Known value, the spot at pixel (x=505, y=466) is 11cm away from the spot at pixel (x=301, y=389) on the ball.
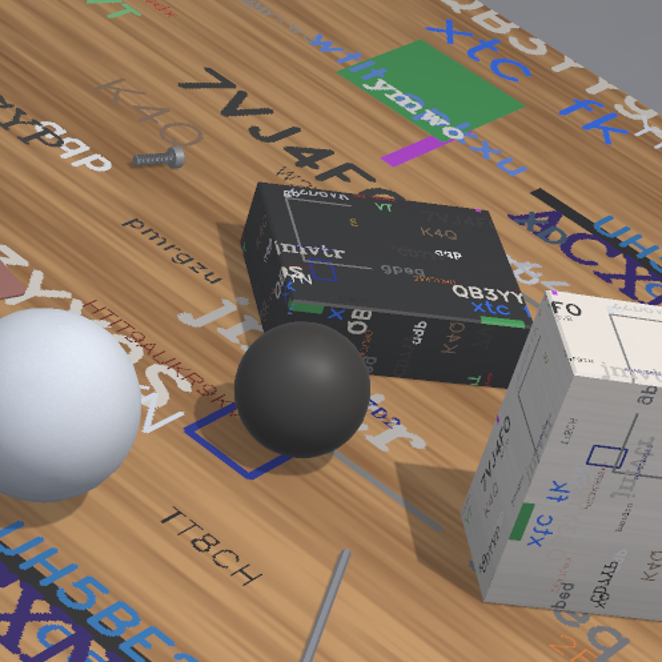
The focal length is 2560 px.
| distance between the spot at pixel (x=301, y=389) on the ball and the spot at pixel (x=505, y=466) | 11cm |
